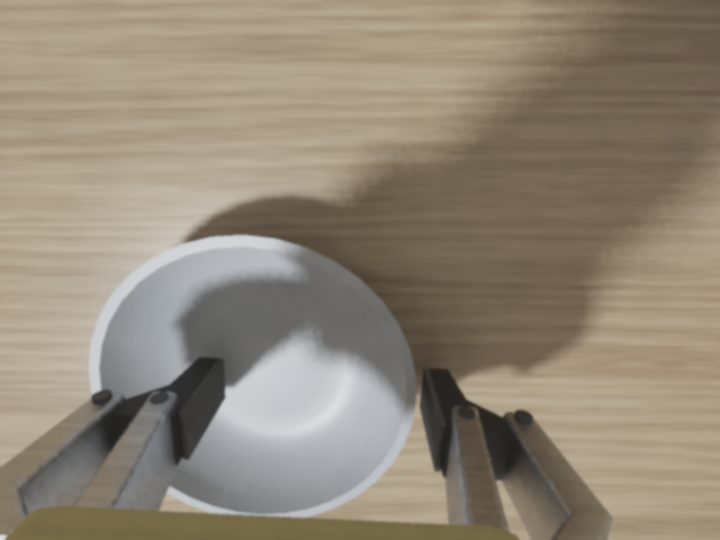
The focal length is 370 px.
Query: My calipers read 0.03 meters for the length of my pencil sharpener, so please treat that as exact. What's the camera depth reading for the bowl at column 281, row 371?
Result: 0.13 meters
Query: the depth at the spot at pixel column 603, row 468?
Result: 0.14 meters
